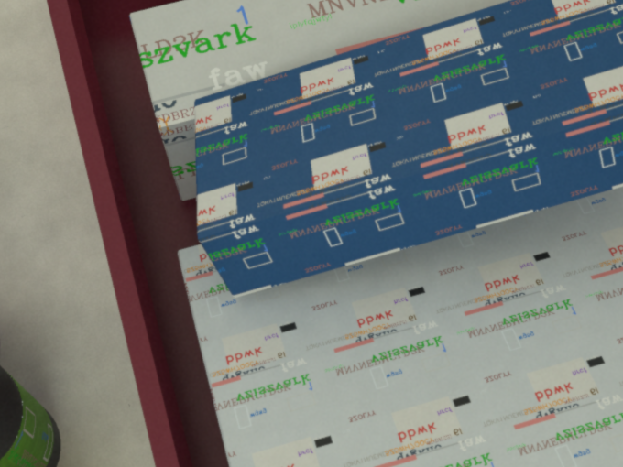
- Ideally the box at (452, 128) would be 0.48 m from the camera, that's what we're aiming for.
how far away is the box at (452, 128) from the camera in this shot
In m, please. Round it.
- 0.43 m
